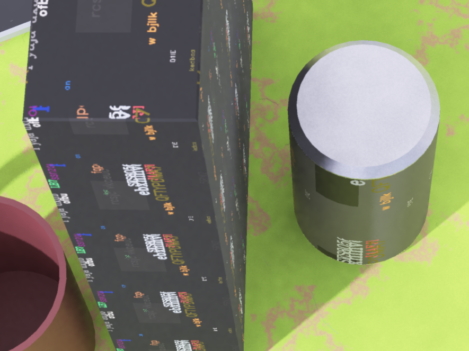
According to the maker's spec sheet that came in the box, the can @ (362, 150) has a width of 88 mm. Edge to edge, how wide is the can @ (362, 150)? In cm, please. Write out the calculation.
Real size ≈ 8.8 cm (your figure)
So the width is 8.8 cm.
